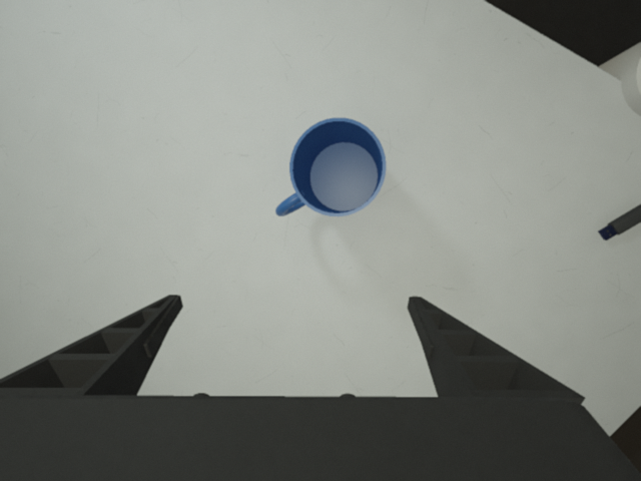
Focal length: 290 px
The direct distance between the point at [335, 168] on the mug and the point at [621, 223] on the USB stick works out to 31 cm.
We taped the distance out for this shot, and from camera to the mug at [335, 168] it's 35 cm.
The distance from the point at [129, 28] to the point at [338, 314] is 45 cm.
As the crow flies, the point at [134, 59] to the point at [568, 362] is 65 cm.
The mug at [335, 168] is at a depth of 35 cm.
